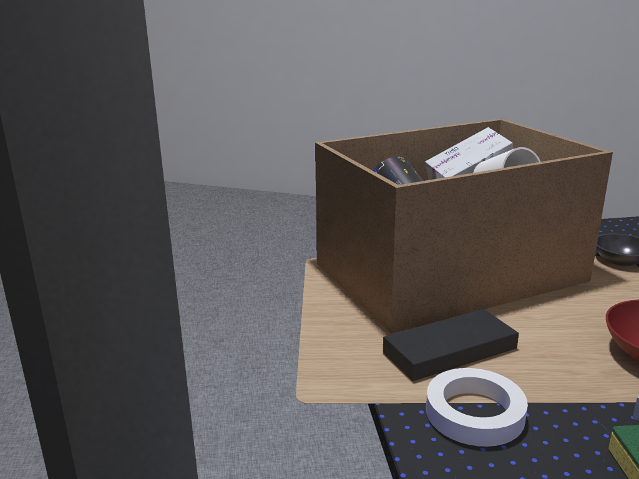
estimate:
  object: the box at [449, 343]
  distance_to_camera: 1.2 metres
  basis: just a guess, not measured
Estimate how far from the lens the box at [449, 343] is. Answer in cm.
84
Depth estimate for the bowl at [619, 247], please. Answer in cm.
115.3
